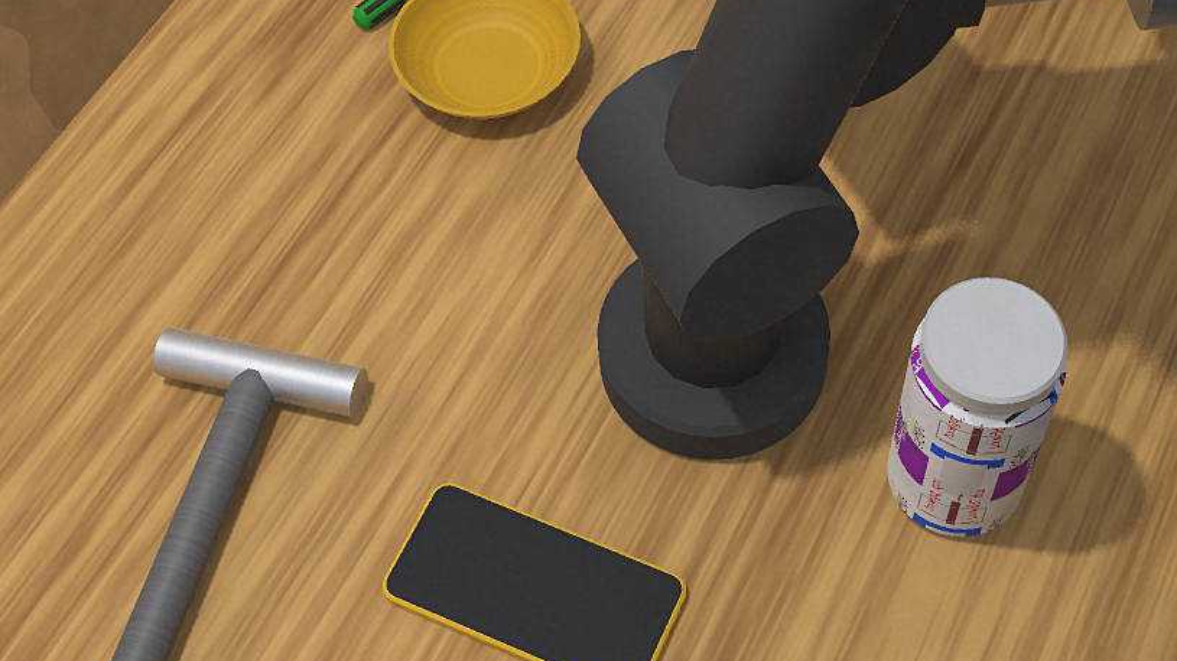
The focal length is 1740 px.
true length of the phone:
0.14 meters
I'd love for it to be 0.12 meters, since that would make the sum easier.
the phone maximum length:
0.14 meters
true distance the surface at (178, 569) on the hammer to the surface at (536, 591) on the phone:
0.18 meters
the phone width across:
0.07 meters
